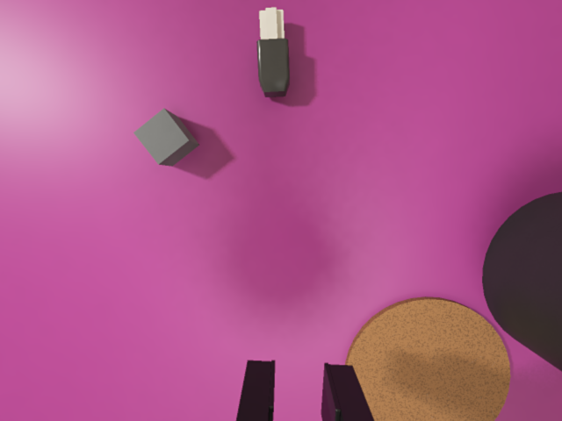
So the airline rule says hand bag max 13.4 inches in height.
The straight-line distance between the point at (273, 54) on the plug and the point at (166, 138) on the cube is 2.6 inches.
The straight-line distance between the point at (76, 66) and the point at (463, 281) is 9.5 inches.
